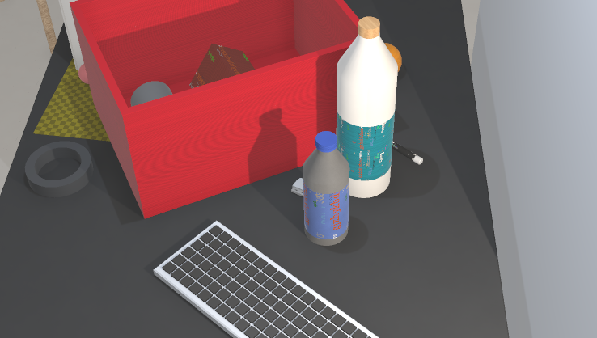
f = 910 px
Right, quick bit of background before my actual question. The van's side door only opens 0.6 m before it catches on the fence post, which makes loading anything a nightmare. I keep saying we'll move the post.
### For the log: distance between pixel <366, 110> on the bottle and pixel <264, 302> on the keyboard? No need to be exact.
Approx. 0.3 m

